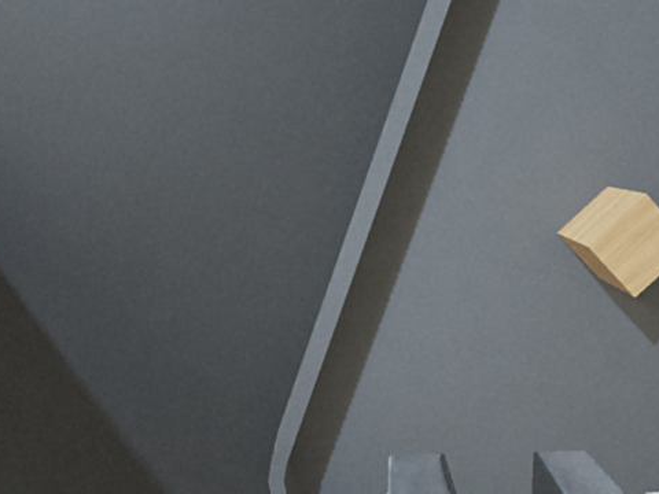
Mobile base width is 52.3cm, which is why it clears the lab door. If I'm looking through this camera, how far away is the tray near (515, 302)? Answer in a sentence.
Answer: The tray near (515, 302) sits 22.3cm from the camera.
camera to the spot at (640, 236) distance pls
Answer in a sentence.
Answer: Along the camera's viewing axis, the spot at (640, 236) is 18.8cm out.
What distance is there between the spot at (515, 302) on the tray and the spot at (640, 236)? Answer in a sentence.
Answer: Taking depth into account, the spot at (515, 302) on the tray and the spot at (640, 236) are 5.4cm apart.
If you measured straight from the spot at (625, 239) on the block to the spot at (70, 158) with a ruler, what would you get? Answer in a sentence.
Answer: A string stretched from the spot at (625, 239) on the block to the spot at (70, 158) would measure 20.7cm.
